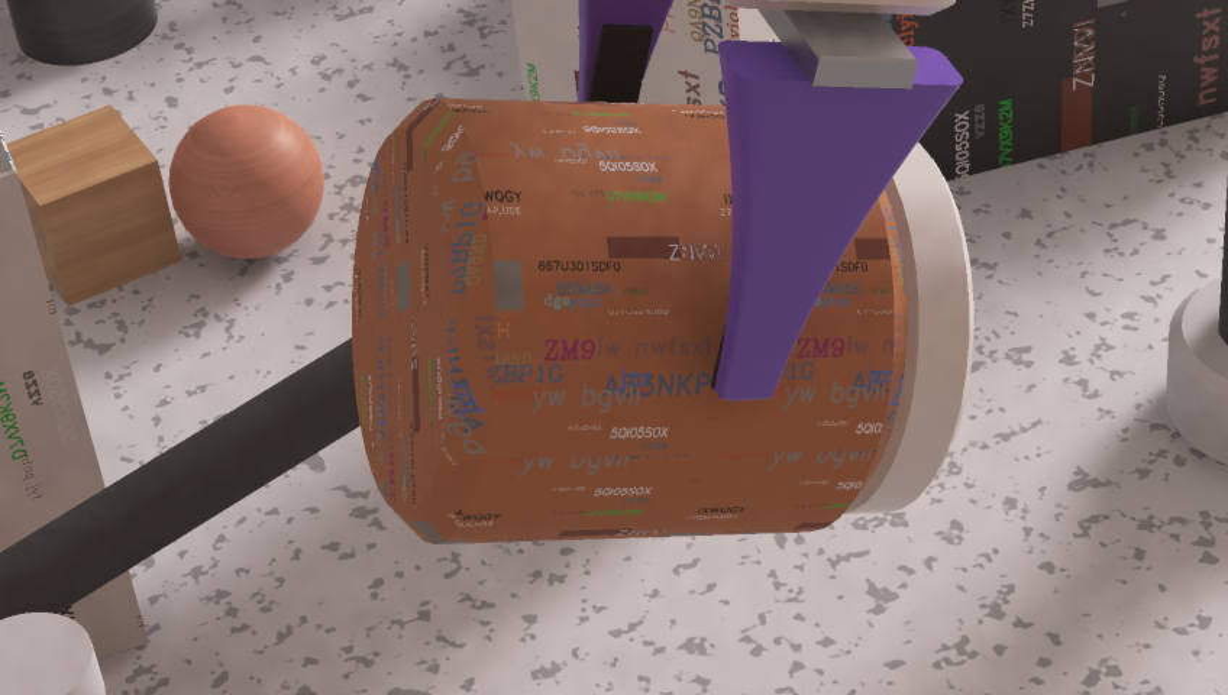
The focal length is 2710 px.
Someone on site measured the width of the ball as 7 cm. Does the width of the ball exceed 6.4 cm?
Yes

